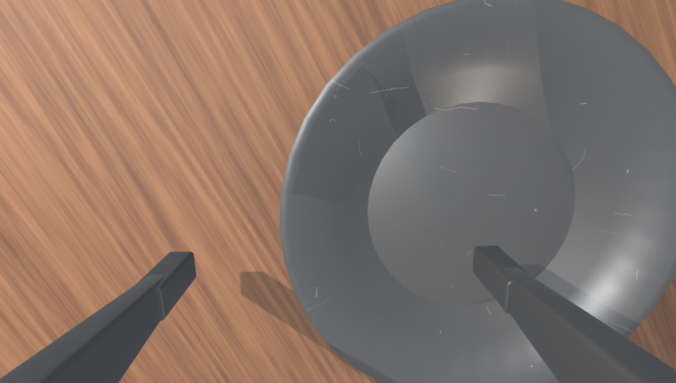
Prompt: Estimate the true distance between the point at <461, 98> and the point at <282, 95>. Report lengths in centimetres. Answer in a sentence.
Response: Measured in 3D, the distance from the point at <461, 98> to the point at <282, 95> is 6.9 cm.

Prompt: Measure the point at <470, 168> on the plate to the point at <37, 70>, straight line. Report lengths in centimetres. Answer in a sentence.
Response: The vector from the point at <470, 168> on the plate to the point at <37, 70> has a length of 17.1 cm.

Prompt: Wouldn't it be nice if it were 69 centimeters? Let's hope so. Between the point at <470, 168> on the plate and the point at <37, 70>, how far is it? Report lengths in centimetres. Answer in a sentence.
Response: Measured in 3D, the distance from the point at <470, 168> on the plate to the point at <37, 70> is 17.1 cm.

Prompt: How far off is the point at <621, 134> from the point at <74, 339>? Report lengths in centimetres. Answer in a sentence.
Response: Taking depth into account, the point at <74, 339> and the point at <621, 134> are 18.4 cm apart.

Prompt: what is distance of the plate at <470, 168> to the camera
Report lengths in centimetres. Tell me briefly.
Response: The plate at <470, 168> sits 15.2 cm from the camera.

